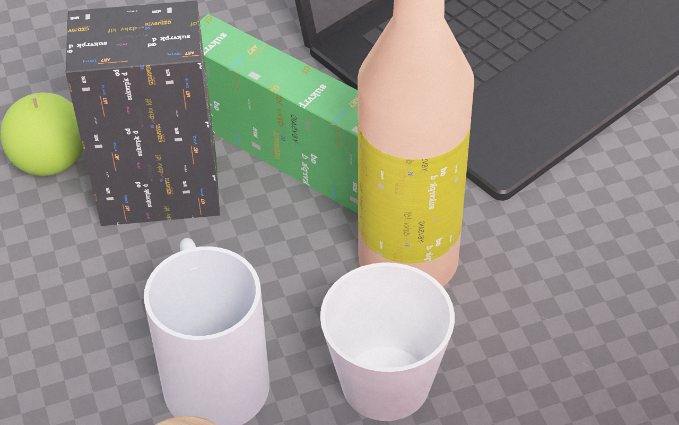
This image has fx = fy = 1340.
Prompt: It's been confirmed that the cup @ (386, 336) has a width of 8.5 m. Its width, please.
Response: That 8.5 m doesn't fit this picture. I'd estimate 8.5 cm.

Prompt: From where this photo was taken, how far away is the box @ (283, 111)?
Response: about 102 cm

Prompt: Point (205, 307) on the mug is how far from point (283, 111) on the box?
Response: about 17.5 cm

